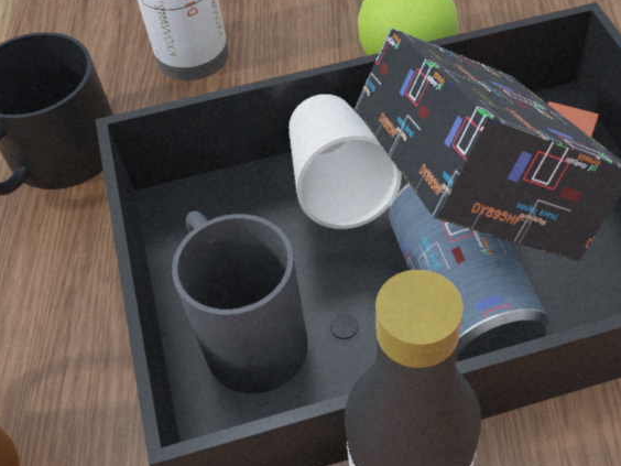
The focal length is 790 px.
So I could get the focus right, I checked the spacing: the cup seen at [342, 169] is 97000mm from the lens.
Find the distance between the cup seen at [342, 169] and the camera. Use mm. Roughly 580mm. The 97000mm figure must have the wrong number or unit.
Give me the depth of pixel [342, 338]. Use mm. About 523mm
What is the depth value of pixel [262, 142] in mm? About 612mm
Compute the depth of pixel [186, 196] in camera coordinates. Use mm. About 609mm
